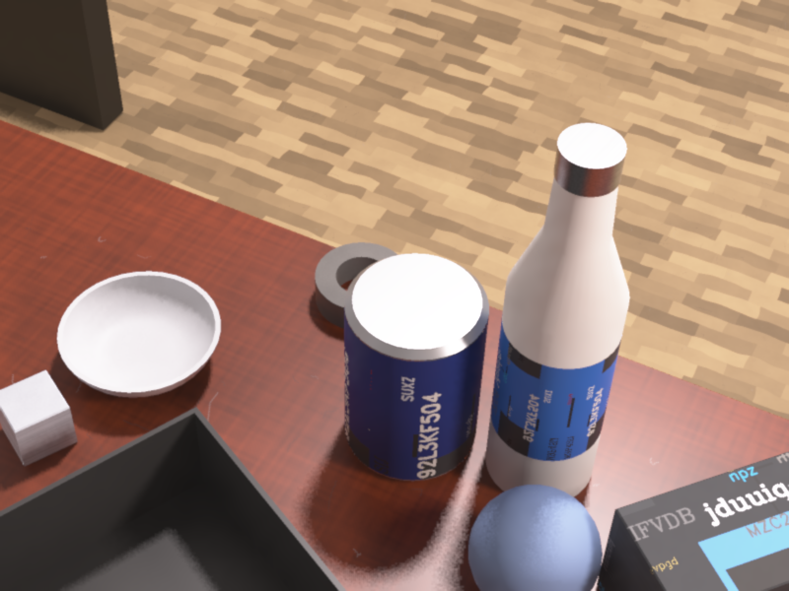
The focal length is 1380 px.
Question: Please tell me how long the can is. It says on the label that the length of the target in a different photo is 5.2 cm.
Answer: 12.5 cm

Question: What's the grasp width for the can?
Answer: 7.2 cm

